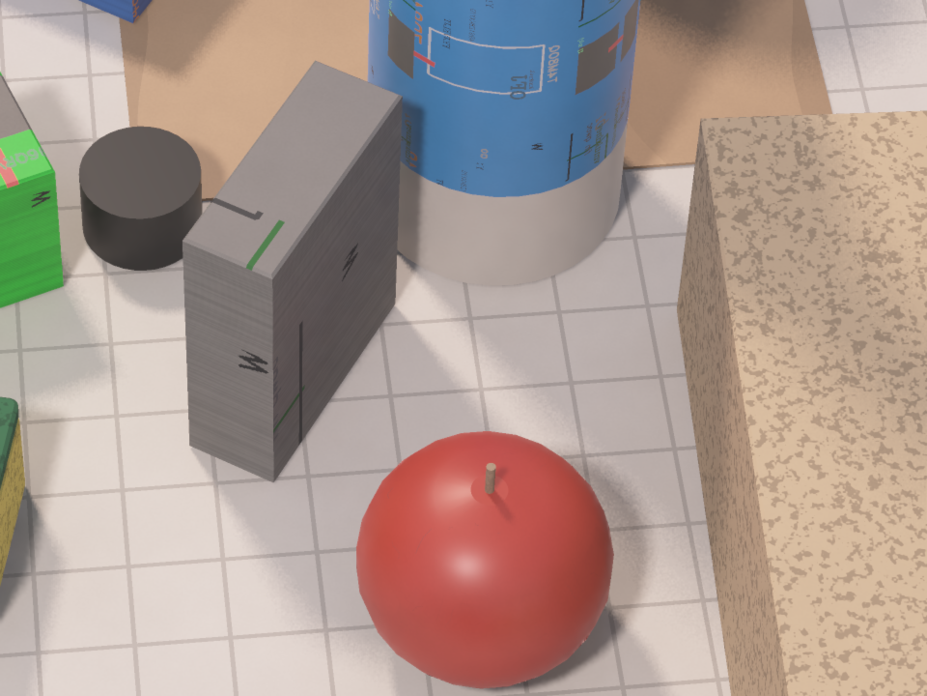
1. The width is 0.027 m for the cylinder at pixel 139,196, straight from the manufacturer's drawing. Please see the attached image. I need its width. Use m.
0.027 m
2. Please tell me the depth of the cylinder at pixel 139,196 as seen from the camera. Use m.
0.865 m
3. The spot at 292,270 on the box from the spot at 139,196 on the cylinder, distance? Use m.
0.082 m
